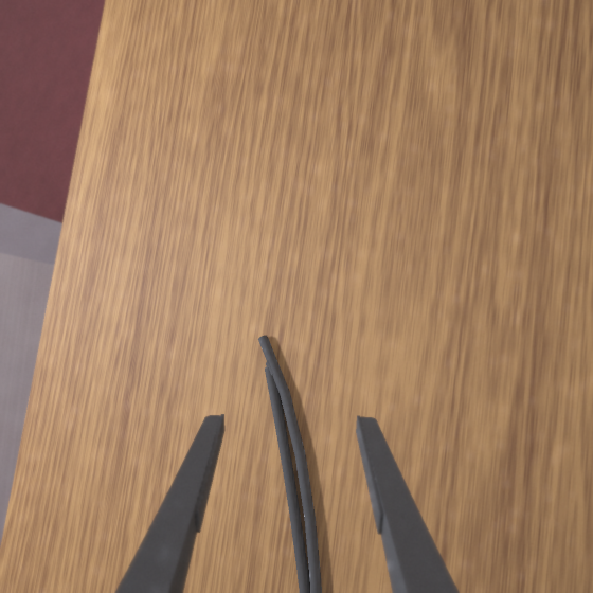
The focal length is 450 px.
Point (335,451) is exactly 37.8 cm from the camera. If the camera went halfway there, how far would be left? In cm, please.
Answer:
18.9 centimetres
